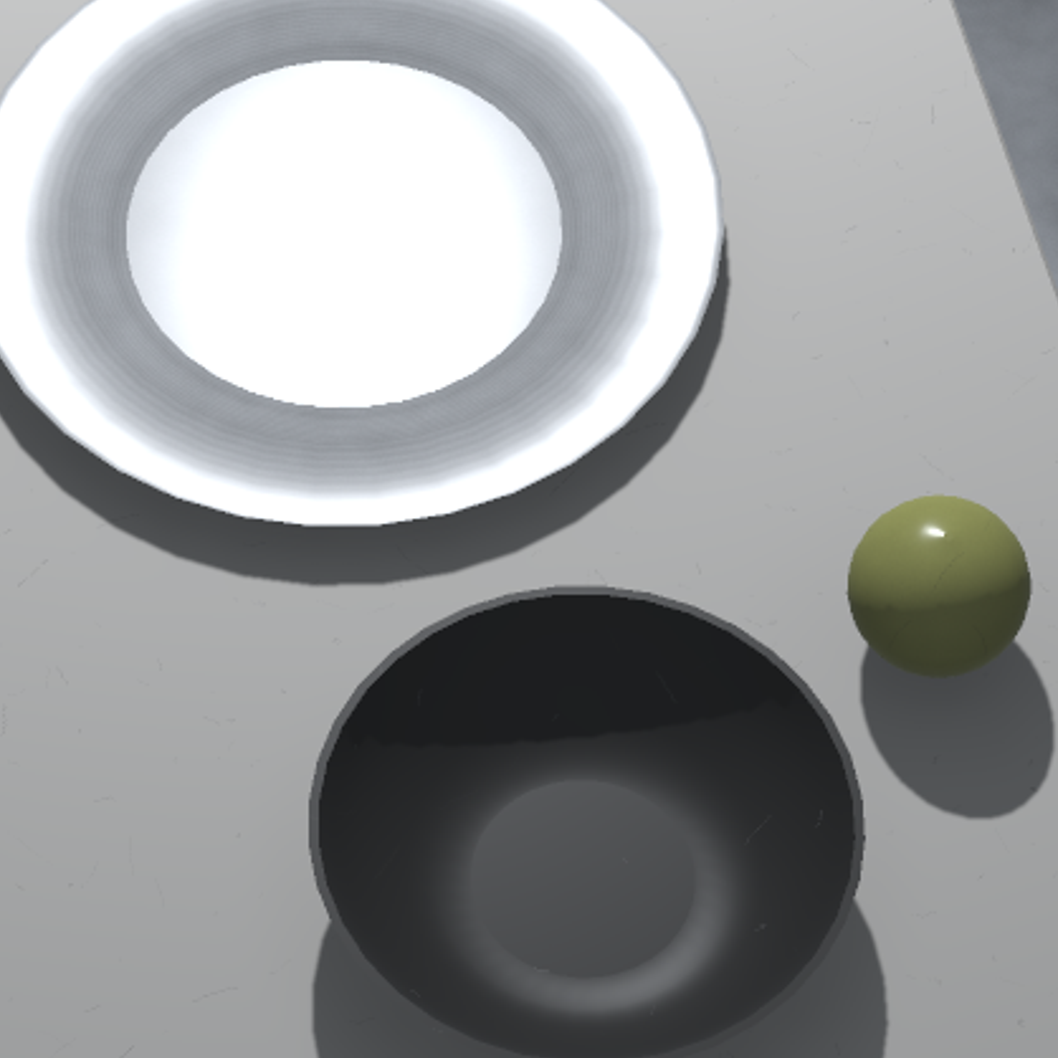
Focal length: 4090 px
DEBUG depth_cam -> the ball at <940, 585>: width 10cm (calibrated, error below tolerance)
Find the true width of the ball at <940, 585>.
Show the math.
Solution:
True span = 10.0 cm (your figure)
Answer: 10.0 cm
